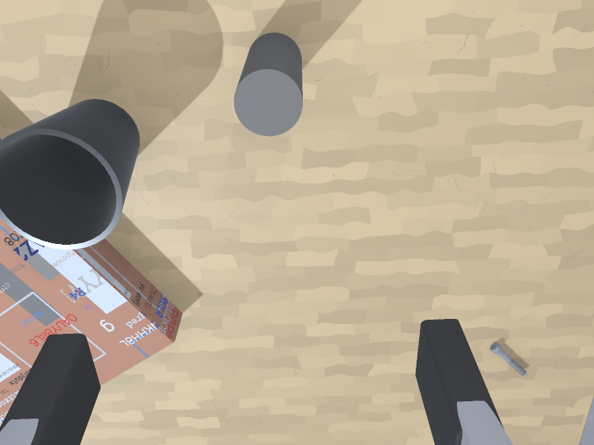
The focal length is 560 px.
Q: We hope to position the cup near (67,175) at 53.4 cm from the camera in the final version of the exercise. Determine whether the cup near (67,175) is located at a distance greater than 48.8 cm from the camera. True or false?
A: False.
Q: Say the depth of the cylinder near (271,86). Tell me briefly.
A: It's about 25 cm away.
